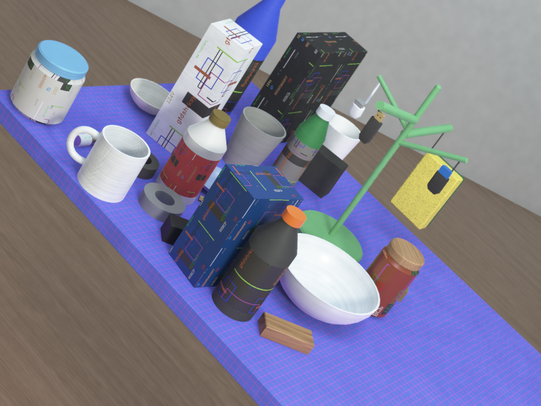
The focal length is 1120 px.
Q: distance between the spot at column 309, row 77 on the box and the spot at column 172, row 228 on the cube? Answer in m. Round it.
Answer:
0.5 m
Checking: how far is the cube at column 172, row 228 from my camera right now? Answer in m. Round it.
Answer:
1.5 m
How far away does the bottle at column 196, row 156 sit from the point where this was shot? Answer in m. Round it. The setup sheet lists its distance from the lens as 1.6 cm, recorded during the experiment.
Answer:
1.6 cm can't be right. It looks like about 1.6 m.
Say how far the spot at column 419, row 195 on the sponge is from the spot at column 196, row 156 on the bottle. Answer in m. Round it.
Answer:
0.4 m
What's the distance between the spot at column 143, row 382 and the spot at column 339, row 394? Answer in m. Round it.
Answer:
1.3 m
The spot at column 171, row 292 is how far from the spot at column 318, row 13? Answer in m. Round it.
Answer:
3.3 m
